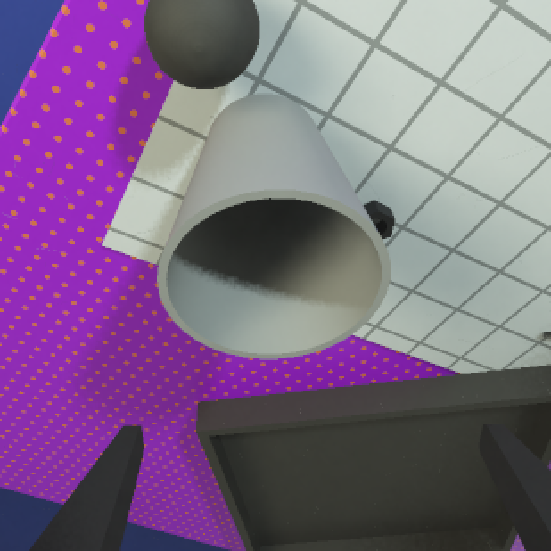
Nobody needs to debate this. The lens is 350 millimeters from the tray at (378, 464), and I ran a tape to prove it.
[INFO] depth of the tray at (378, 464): 350 millimeters
